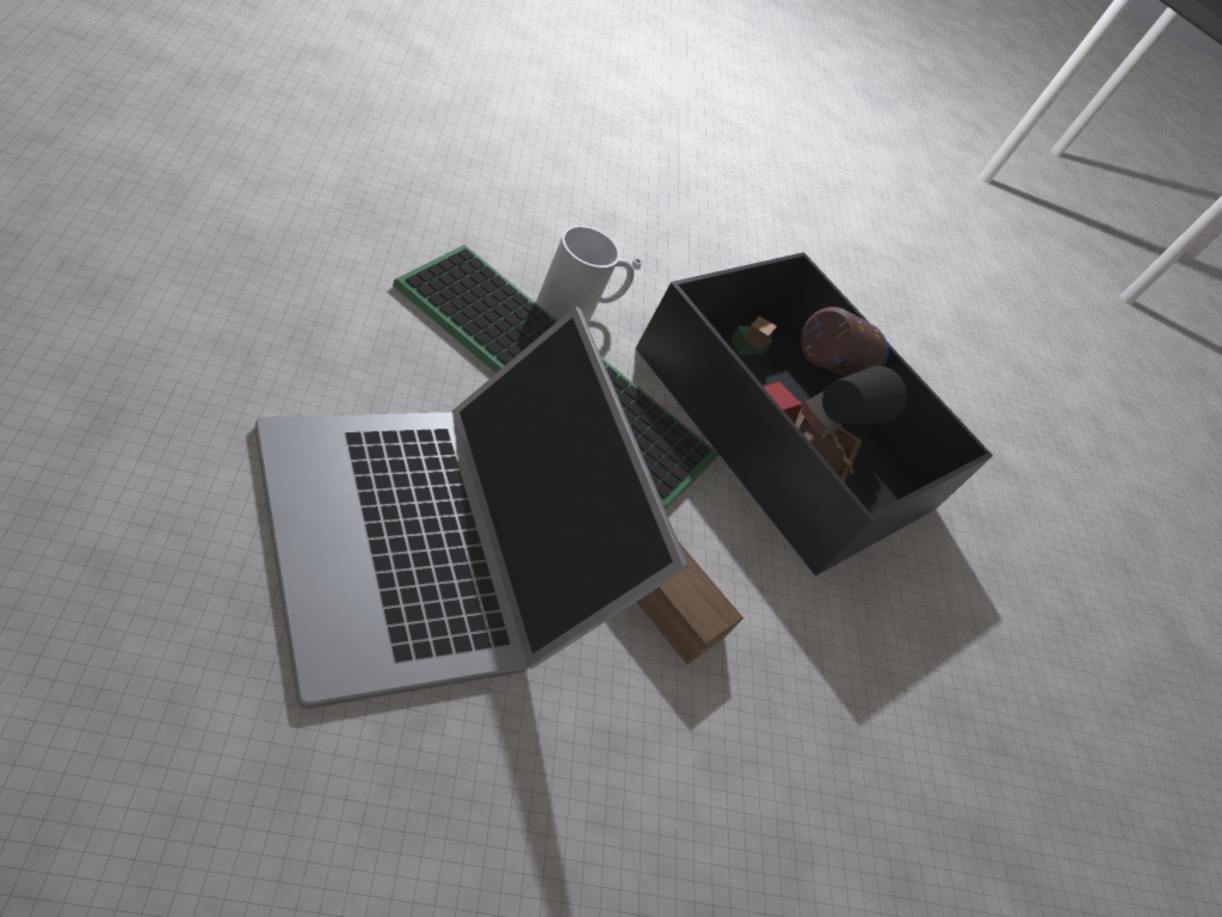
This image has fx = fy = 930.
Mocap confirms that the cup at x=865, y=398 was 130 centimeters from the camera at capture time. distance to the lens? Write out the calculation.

Depth: about 130.0 cm (your figure)
So the depth is 130.0 cm.
